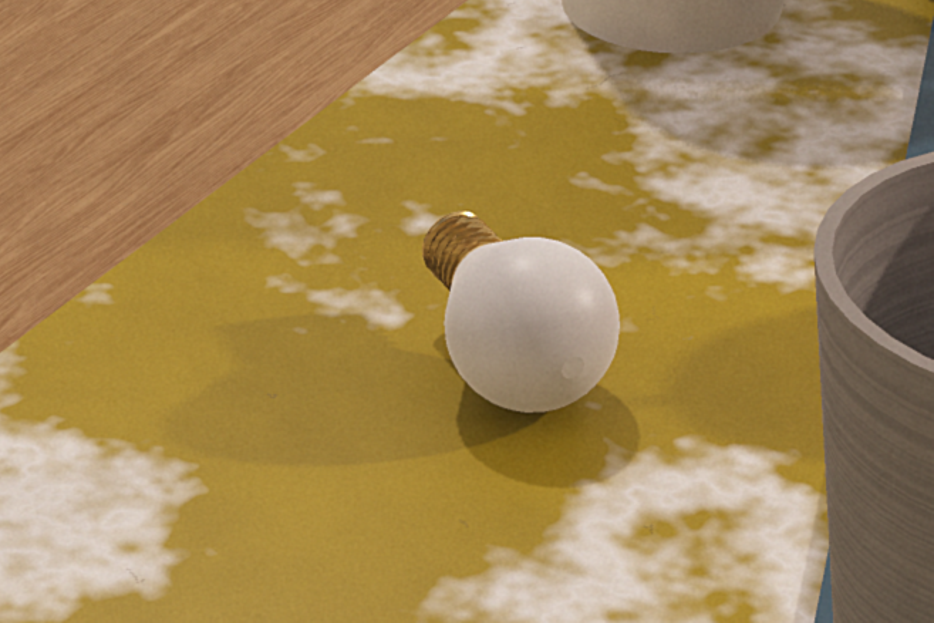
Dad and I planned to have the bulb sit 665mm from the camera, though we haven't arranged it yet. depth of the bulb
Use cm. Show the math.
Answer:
True span ≈ 3.7 cm
Endpoints: (445, 327), (608, 282)
Span in pixels = √((608 − 445)² + (327 − 282)²) = 169 px
Focal length ≈ 3000 px
Depth = focal length × true span / span in pixels = 3000 × 3.7 / 169 = 65.7 cm
